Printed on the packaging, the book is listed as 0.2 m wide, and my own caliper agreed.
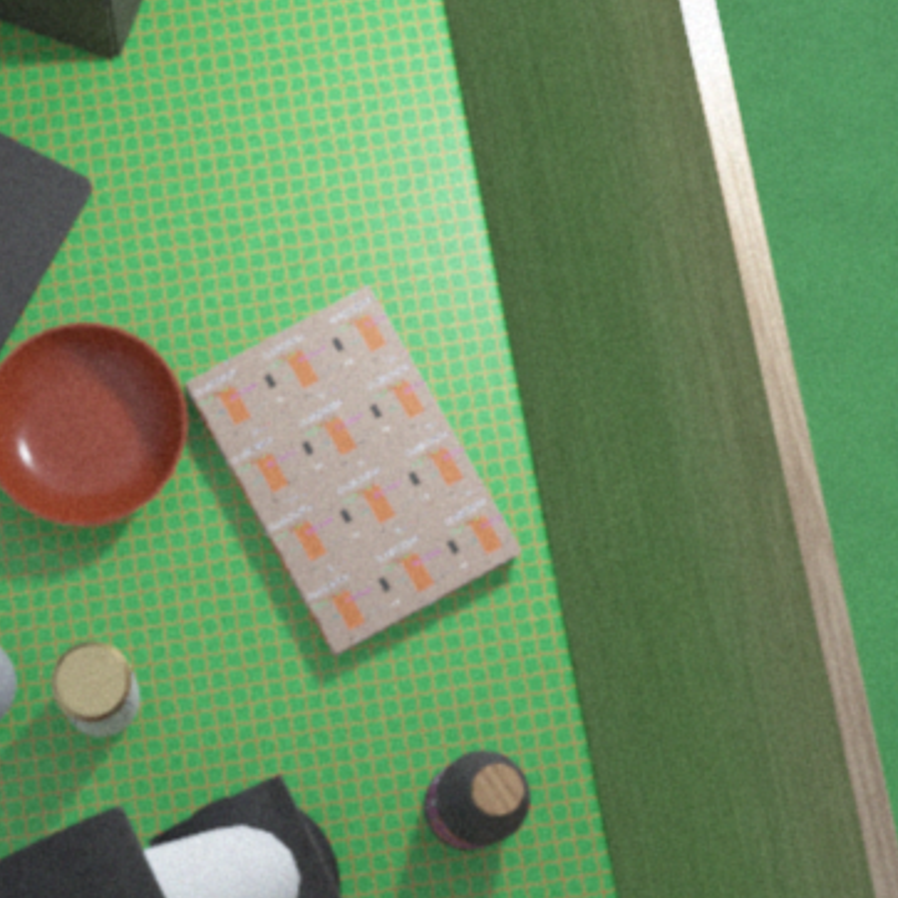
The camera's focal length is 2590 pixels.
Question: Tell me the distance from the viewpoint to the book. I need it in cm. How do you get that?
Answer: Real span: about 20.0 cm (your figure)
Edges: (258, 521), (445, 417)
Apparent span = sqrt((445 - 258)^2 + (521 - 417)^2) = 214 px
Distance from the camera = focal length * real span / apparent span = 2590 * 20.0 / 214 = 242.1 cm
